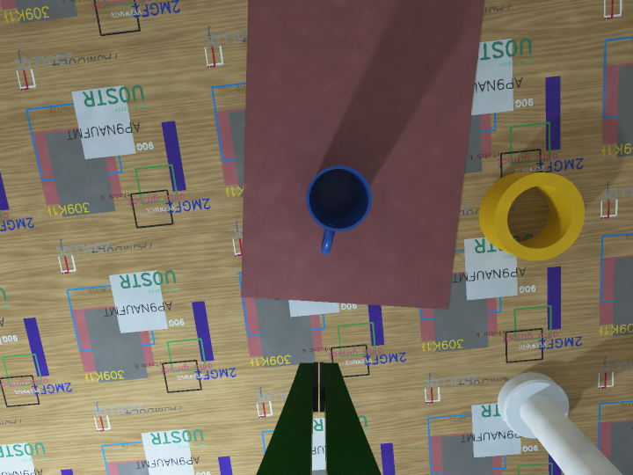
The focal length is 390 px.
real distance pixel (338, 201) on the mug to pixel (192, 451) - 432 mm
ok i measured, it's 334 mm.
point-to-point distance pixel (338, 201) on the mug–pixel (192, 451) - 334 mm
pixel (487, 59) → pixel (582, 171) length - 146 mm
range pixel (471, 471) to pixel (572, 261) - 263 mm
